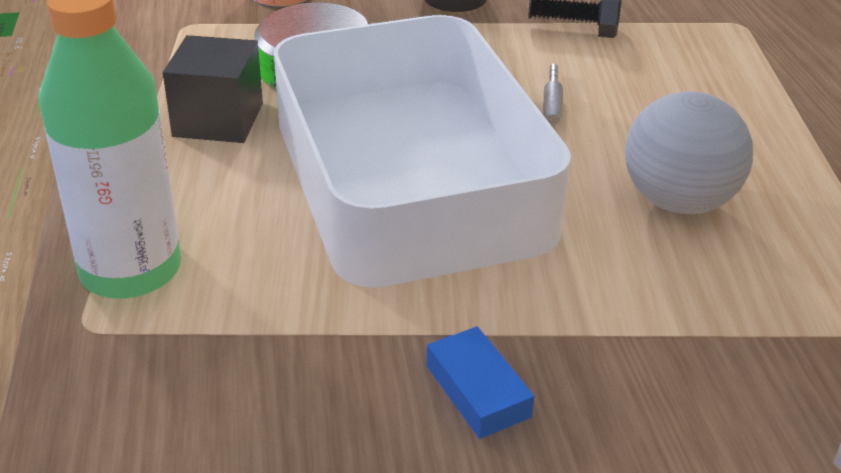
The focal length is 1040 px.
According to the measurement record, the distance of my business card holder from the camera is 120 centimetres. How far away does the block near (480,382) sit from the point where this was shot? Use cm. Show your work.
Real size ~ 3.2 cm
Opposite edges: (452, 400), (505, 362)
Apparent size = sqrt((505 - 452)**2 + (400 - 362)**2) = 65 px
Depth = focal length * real size / apparent size = 1040 * 3.2 / 65 = 51.2 cm
